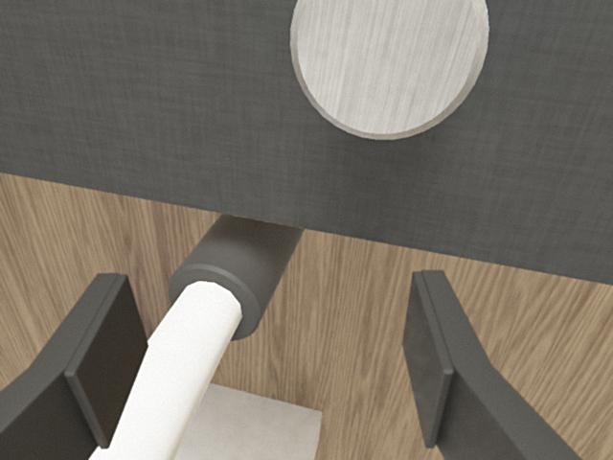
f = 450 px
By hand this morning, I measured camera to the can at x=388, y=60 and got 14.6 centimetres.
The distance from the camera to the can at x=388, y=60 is 14.6 centimetres.
